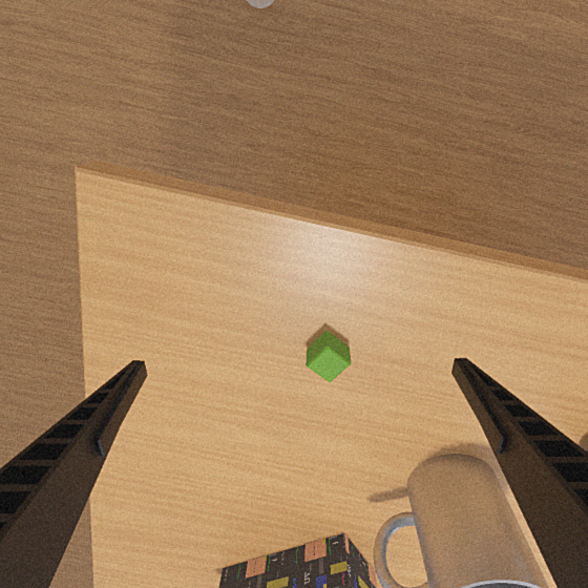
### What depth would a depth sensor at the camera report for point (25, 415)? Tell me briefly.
The distance from the camera to point (25, 415) is 162 cm.

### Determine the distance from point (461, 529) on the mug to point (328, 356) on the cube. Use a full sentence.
A straight line from point (461, 529) on the mug to point (328, 356) on the cube would be 15 cm long.

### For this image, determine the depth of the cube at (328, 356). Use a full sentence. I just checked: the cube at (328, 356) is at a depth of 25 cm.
The distance between the lens and the cube at (328, 356) is 25 cm.

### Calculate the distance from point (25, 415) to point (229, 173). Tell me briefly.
Straight-line distance, point (25, 415) to point (229, 173): 136 cm.

